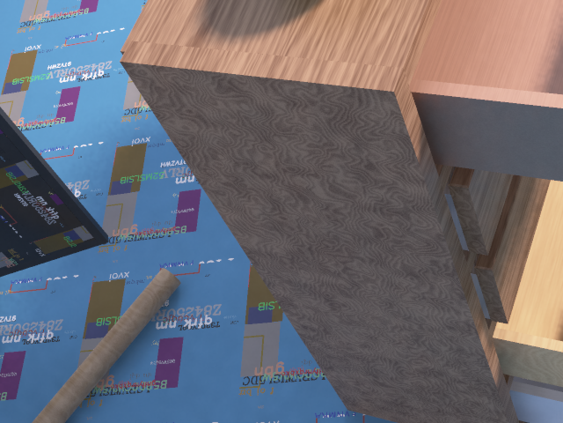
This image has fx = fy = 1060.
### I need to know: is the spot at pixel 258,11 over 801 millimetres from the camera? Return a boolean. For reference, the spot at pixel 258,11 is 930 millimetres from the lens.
true

